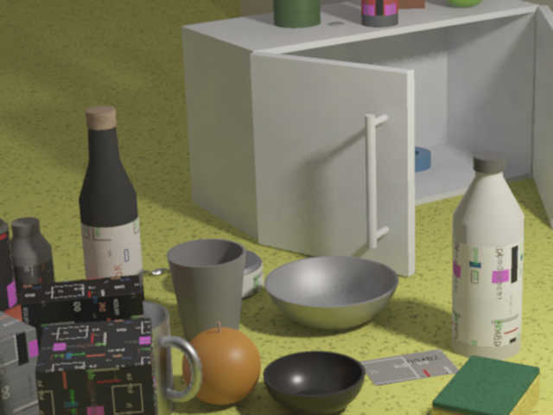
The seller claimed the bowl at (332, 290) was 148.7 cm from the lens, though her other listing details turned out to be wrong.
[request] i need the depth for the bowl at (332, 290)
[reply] around 142.5 cm
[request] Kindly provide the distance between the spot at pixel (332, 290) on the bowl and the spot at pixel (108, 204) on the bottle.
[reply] around 26.7 cm
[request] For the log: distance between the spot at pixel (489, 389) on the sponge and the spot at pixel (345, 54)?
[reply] around 77.6 cm
